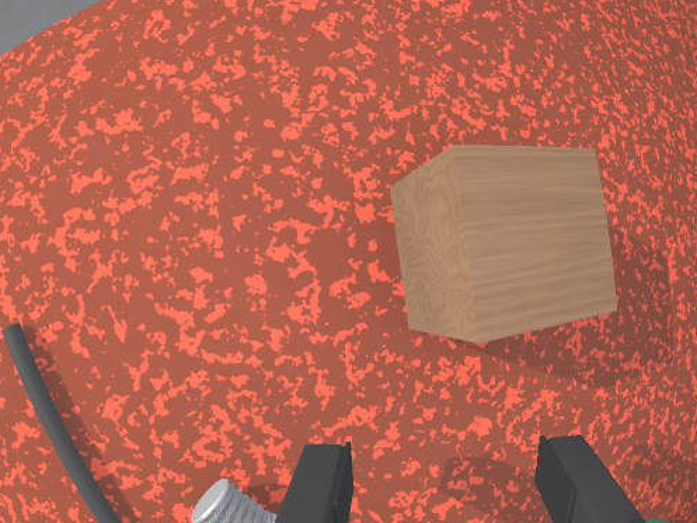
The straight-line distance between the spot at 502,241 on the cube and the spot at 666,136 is 15.4cm.
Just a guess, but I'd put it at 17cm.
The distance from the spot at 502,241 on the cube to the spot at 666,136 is 15.4cm.
